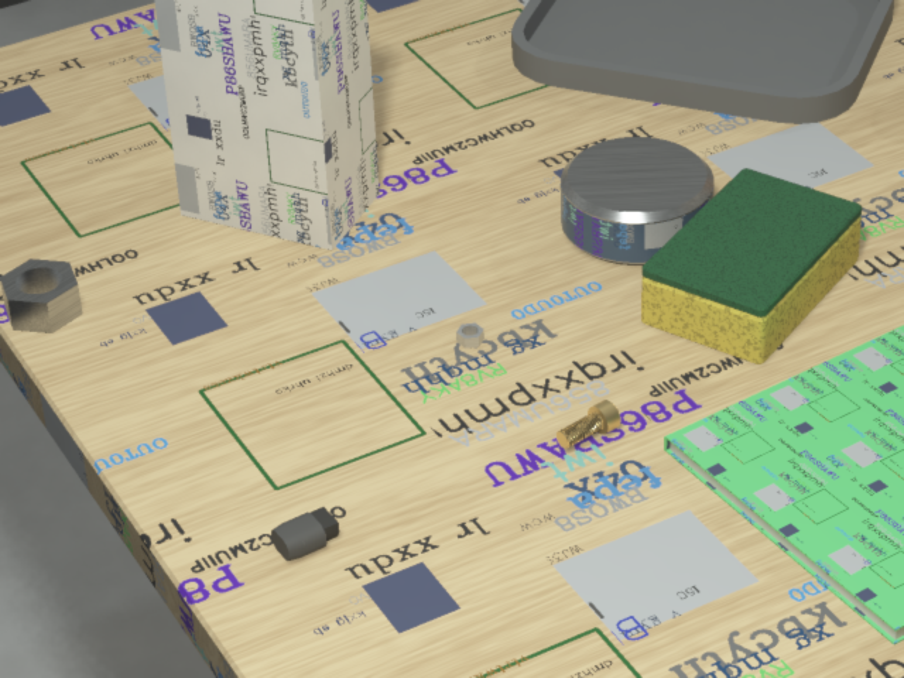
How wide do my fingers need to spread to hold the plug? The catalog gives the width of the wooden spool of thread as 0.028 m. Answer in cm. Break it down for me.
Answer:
Distance ~ 118.3 cm
Edges: (298, 516), (313, 551)
Span in the image = sqrt((313 - 298)**2 + (551 - 516)**2) = 38 px
Focal length ~ 2490 px
Real span = distance * span in the image / focal length = 118.3 * 38 / 2490 = 1.8 cm
